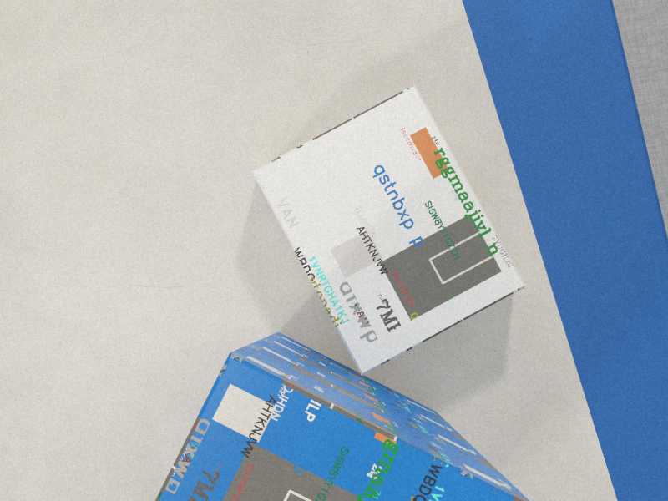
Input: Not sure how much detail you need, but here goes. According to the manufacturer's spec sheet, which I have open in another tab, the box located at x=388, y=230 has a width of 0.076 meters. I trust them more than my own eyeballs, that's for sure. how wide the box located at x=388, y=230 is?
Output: 0.076 meters.
